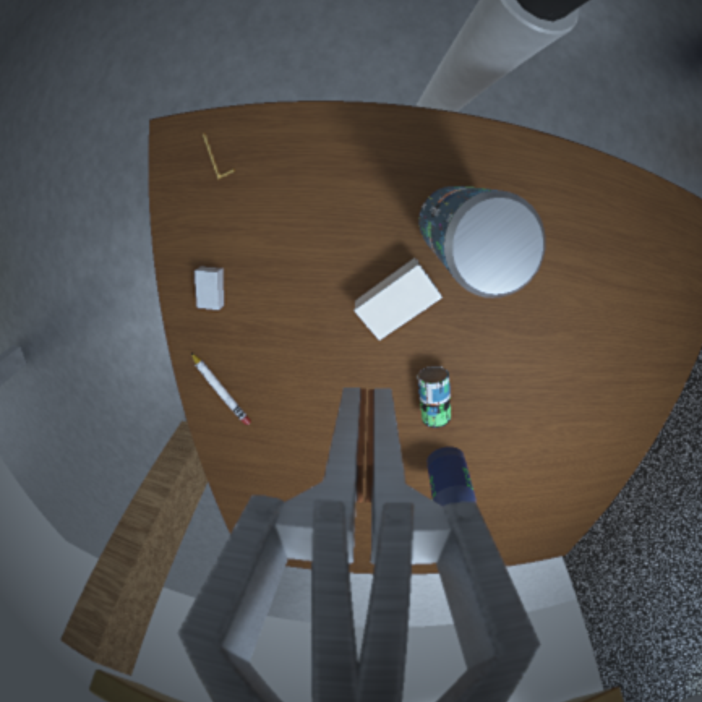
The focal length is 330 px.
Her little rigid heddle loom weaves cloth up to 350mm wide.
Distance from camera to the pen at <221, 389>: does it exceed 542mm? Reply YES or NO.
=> NO
